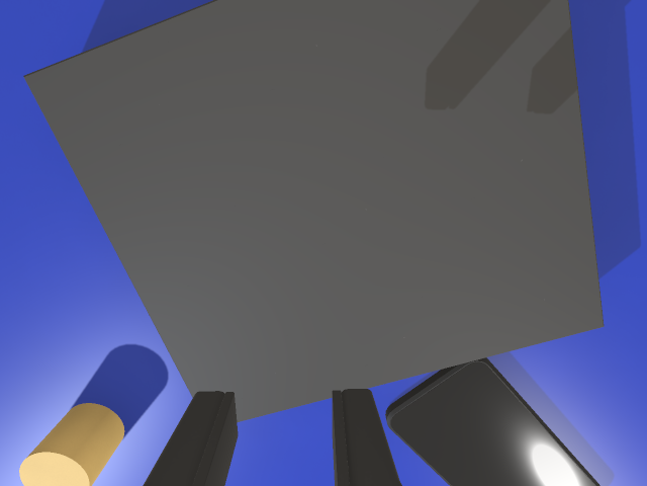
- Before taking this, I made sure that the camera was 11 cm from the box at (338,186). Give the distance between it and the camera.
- 11 cm
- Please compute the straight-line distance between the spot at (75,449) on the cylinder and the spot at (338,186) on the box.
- 14.2 cm
